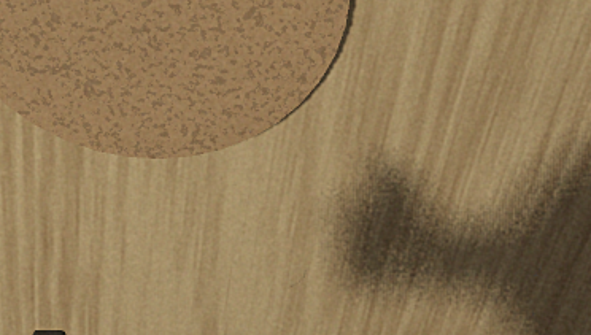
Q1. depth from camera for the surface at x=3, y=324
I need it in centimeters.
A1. About 28.1 cm

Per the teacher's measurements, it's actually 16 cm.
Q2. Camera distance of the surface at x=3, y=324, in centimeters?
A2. 16 cm

